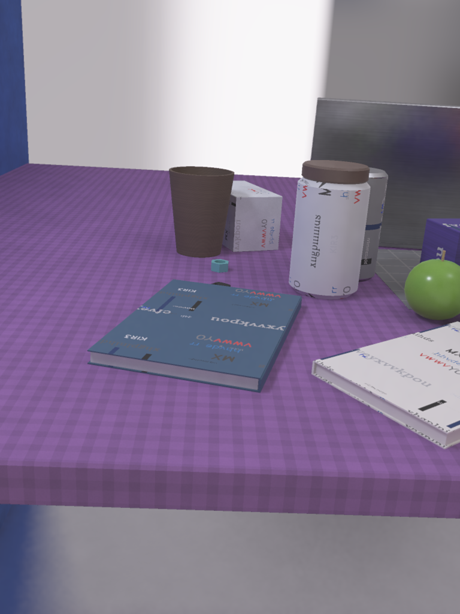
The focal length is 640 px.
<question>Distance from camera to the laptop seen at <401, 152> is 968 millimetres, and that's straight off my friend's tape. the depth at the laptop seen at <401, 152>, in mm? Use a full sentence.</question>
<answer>Relative to the camera, the laptop seen at <401, 152> sits at a depth of 968 millimetres.</answer>
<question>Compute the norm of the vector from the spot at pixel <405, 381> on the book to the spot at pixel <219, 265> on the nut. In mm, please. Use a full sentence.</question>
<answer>A straight line from the spot at pixel <405, 381> on the book to the spot at pixel <219, 265> on the nut would be 377 millimetres long.</answer>
